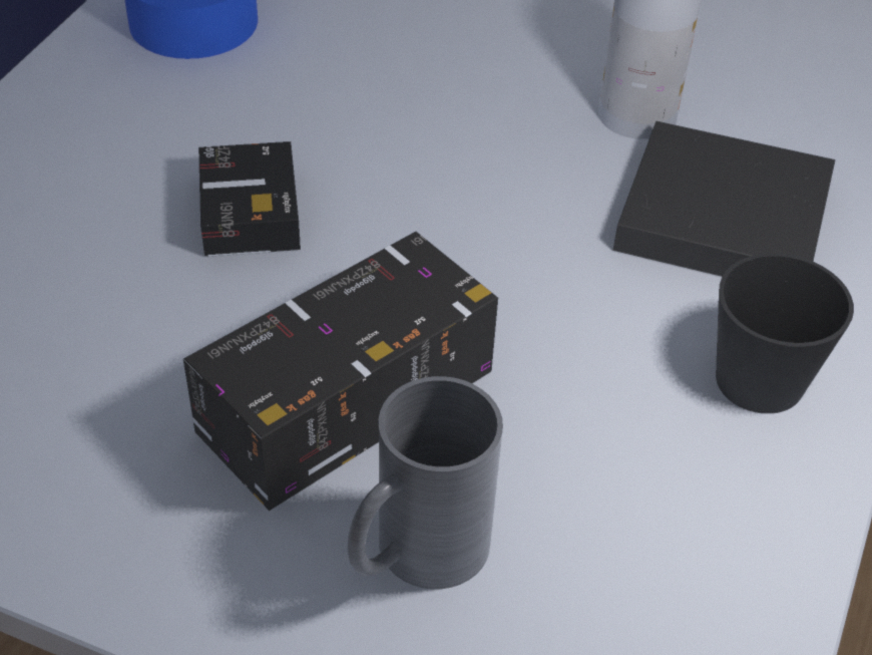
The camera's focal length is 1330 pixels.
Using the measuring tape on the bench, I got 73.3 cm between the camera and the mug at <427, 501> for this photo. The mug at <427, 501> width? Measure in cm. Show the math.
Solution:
Depth ≈ 73.3 cm (as stated)
Edges: (379, 470), (495, 495)
Size in the image = √((495 − 379)² + (495 − 470)²) = 119 px
True size = depth × size in the image ÷ focal length = 73.3 × 119 ÷ 1330 = 6.6 cm
